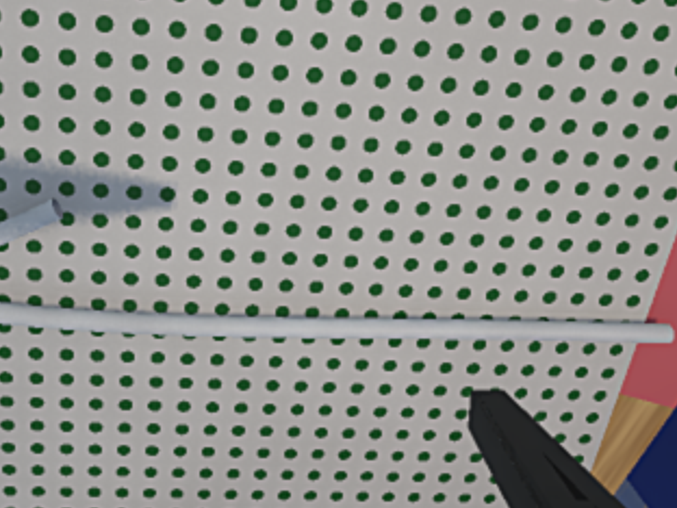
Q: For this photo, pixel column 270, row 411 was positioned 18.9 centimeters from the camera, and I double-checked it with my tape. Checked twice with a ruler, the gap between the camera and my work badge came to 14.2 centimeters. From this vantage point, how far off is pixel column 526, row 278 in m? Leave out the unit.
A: 0.184
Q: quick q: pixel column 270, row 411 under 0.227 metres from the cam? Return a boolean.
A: True
